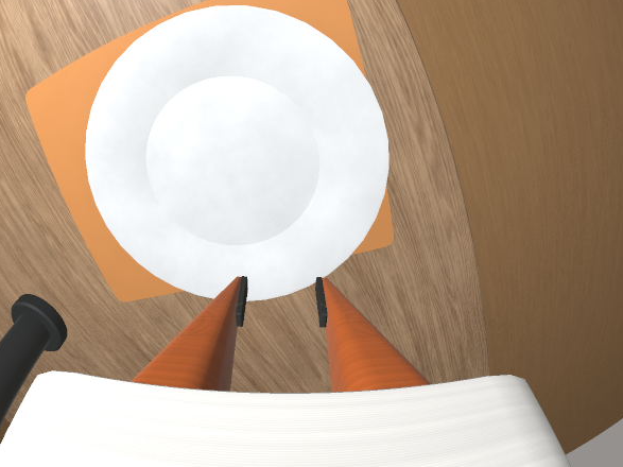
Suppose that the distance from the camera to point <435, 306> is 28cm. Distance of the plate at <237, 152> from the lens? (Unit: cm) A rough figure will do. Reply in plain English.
The distance from the camera to the plate at <237, 152> is 21cm.

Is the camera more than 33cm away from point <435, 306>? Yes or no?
no

